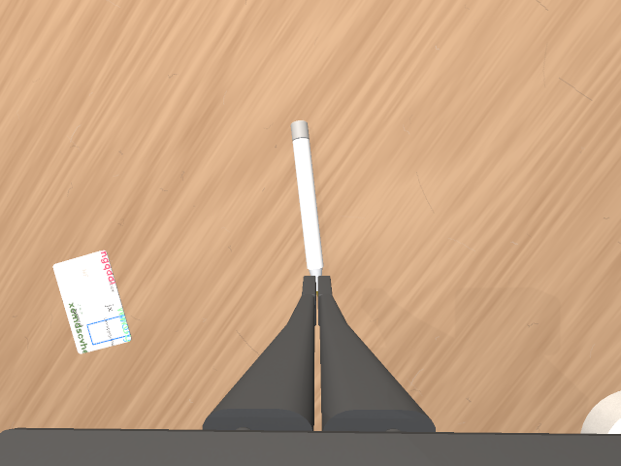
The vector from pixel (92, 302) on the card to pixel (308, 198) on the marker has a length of 21.8 centimetres.
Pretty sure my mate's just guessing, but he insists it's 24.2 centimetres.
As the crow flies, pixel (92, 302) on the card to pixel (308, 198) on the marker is 21.8 centimetres.
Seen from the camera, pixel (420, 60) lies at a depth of 21.8 centimetres.
